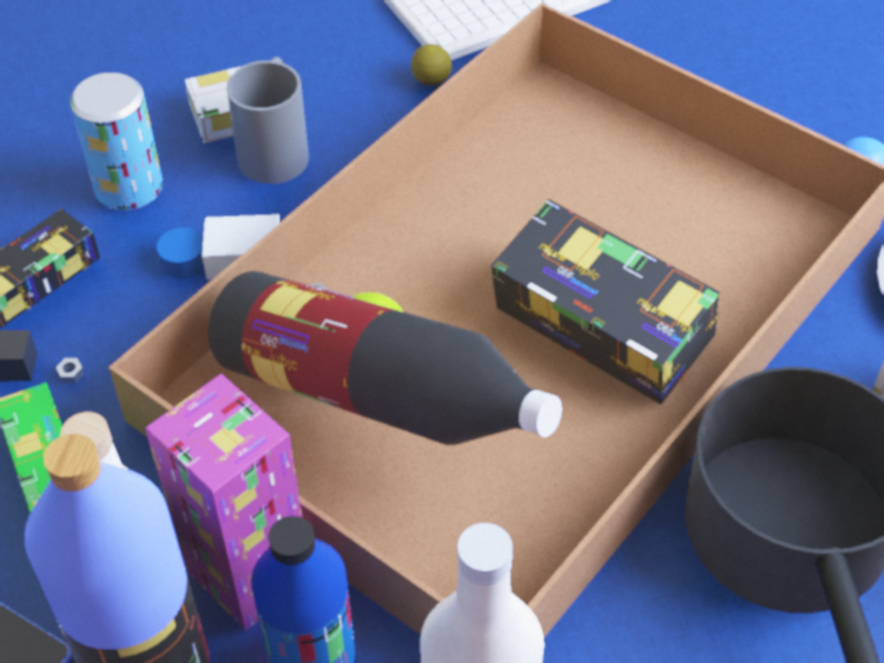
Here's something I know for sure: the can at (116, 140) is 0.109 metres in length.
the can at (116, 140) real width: 0.054 metres
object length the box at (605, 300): 0.158 metres
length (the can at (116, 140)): 0.109 metres
